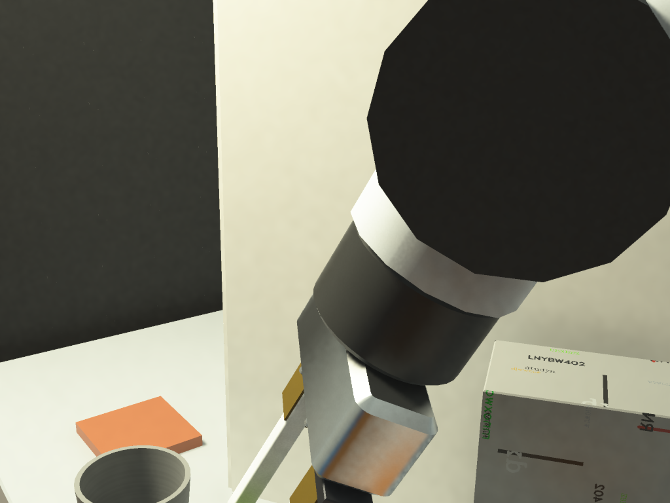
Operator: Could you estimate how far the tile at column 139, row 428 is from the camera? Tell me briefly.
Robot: 72.6cm from the camera.
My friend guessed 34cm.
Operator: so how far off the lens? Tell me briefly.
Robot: Roughly 72.6cm from the viewpoint.
